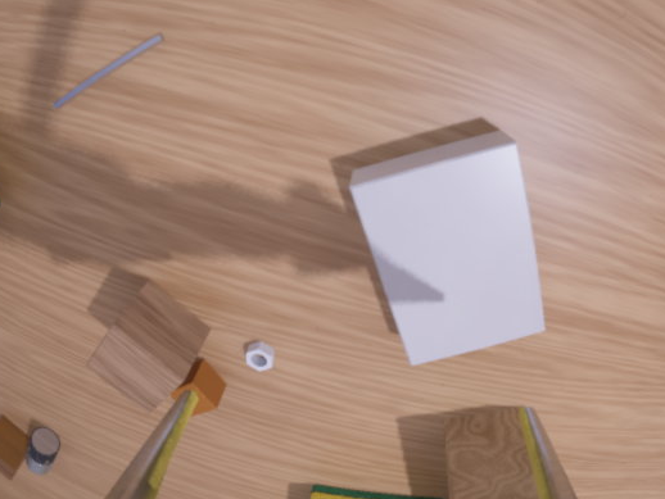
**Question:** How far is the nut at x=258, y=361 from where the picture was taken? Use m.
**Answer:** 0.22

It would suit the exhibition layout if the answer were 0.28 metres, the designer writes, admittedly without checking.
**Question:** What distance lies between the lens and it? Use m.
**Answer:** 0.22

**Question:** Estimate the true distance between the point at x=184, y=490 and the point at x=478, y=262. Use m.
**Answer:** 0.29

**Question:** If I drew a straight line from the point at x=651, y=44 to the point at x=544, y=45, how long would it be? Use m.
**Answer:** 0.05

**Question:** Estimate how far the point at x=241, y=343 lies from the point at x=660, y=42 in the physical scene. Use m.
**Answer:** 0.24

